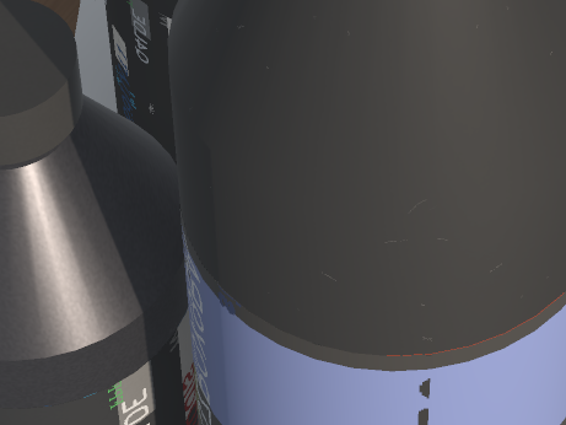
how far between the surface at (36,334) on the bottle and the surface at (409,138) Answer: 4.4 inches
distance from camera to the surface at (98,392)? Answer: 18.4 inches
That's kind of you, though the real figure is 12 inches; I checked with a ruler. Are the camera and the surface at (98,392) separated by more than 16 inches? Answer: no
